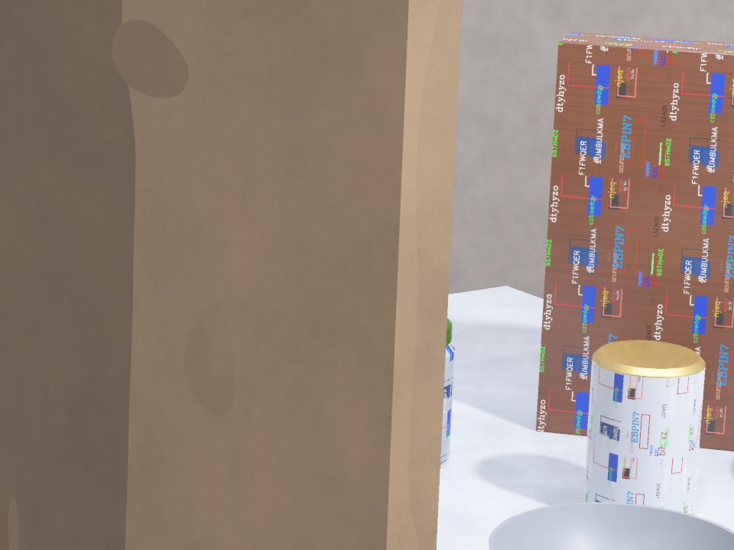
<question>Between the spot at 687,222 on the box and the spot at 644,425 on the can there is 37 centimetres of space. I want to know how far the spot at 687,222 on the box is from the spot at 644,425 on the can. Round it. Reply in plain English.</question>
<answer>Straight-line distance, the spot at 687,222 on the box to the spot at 644,425 on the can: 37 centimetres.</answer>
